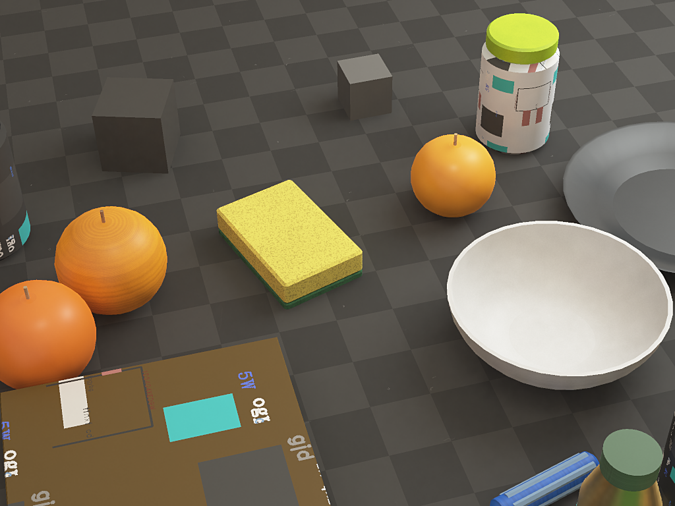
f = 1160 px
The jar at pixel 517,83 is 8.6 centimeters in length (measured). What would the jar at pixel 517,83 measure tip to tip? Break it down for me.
True size ~ 8.6 cm (given)
So the length is 8.6 cm.
